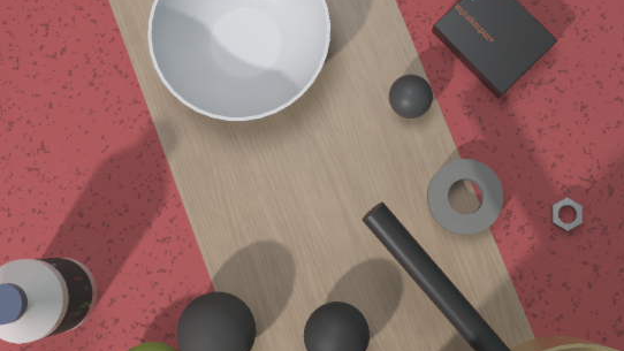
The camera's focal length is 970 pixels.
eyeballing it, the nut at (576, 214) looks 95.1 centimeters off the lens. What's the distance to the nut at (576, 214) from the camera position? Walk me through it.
Real size ~ 2.7 cm
Edge pixels: (550, 214), (580, 214)
Size in pixels = 580 - 550 = 30 px
Distance from the camera = focal length * real size / size in pixels = 970 * 2.7 / 30 = 87.3 cm
